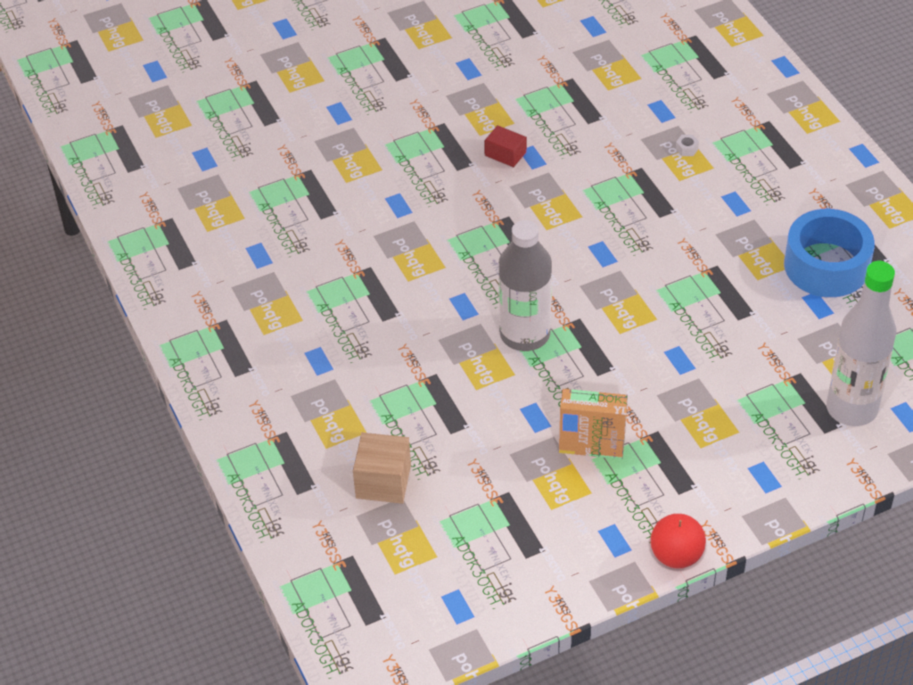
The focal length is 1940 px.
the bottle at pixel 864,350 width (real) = 0.2 feet.
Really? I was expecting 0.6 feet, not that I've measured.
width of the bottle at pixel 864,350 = 0.2 feet.
